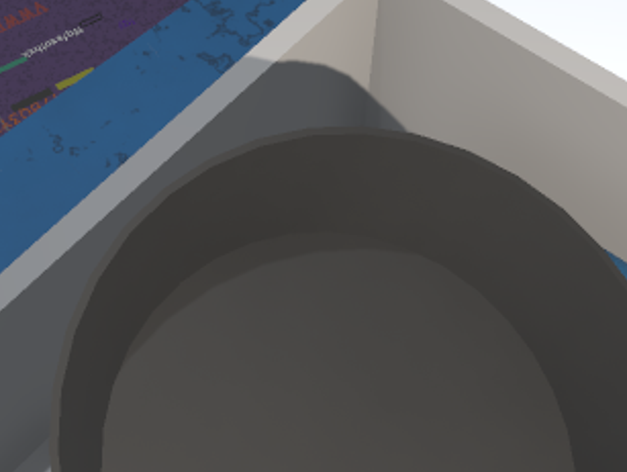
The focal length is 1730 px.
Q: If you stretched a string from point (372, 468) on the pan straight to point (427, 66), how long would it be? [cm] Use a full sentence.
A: Taking depth into account, point (372, 468) on the pan and point (427, 66) are 24 cm apart.
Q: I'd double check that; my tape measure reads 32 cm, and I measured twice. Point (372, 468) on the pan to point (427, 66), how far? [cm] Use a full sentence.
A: The segment joining point (372, 468) on the pan and point (427, 66) has a length of 32 cm.
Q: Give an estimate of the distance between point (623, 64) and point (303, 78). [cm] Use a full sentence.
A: A straight line from point (623, 64) to point (303, 78) would be 29 cm long.
